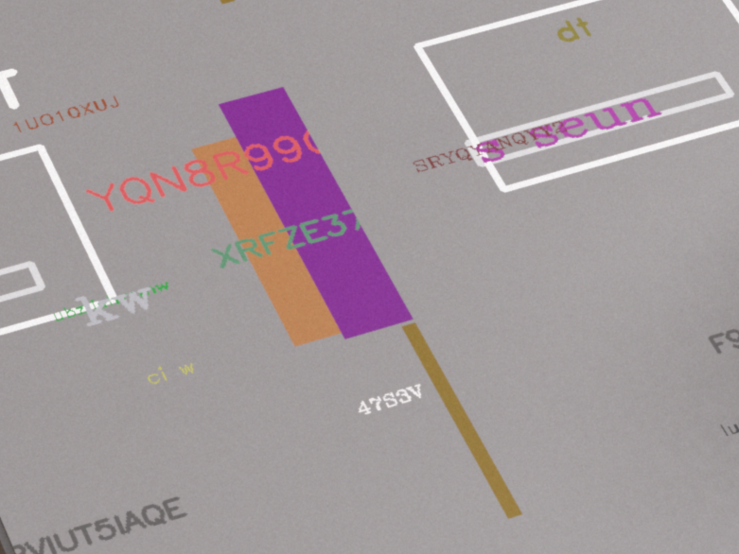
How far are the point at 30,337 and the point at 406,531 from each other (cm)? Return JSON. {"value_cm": 6.1}
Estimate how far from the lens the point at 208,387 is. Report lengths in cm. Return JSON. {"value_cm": 46.5}
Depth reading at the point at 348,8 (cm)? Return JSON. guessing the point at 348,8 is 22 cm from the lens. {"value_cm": 51.6}
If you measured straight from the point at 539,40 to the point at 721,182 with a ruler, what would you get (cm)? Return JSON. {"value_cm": 3.9}
